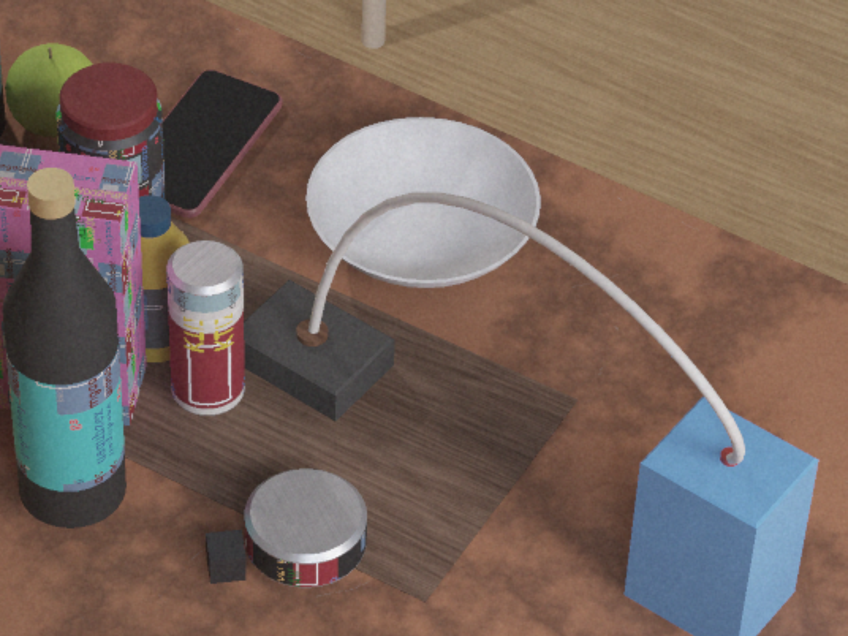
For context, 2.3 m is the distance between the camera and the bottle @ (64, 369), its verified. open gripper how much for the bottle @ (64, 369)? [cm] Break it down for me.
Depth ≈ 230.0 cm (given)
Opposite edges: (6, 351), (117, 344)
Size in pixels = sqrt((117 - 6)^2 + (351 - 344)^2) = 111 px
Focal length ≈ 3330 px
Real size = depth * size in pixels / focal length = 230.0 * 111 / 3330 = 7.7 cm
